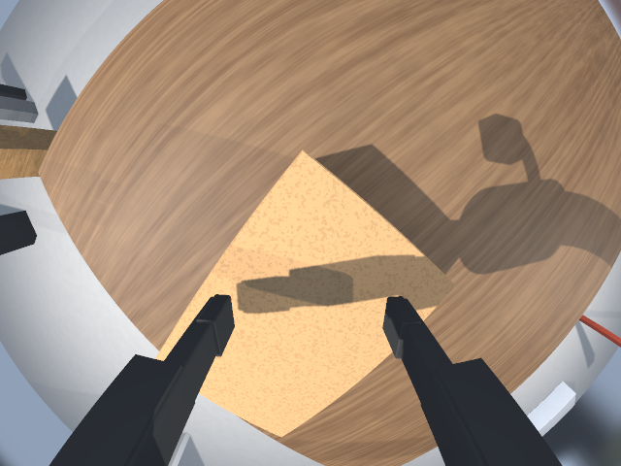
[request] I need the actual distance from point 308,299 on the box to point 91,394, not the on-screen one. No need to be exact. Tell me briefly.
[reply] Around 280 centimeters.
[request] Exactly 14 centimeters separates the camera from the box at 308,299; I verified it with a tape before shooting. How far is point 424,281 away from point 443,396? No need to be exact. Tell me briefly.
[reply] Straight line: 9 centimeters.
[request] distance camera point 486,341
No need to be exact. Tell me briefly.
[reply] Depth: 23 centimeters.
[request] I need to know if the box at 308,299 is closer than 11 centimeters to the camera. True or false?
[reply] false
